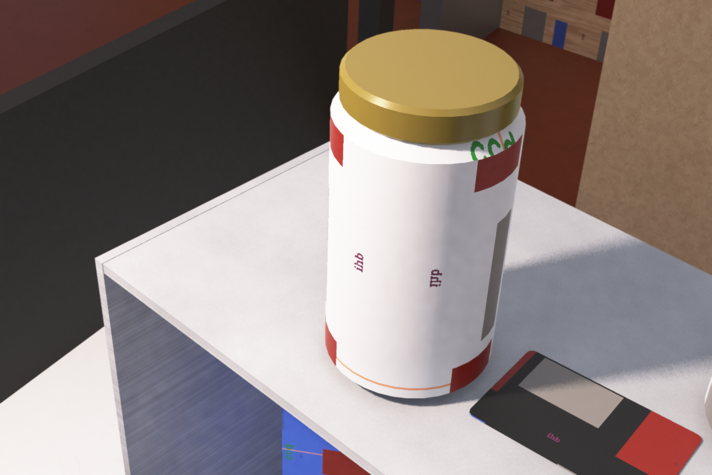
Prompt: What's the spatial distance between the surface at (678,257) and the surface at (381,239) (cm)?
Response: about 145.1cm

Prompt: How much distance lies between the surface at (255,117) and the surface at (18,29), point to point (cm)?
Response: about 264.8cm

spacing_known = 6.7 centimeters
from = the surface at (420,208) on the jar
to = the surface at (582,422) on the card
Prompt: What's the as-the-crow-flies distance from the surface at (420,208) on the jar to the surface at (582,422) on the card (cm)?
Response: 6.7cm

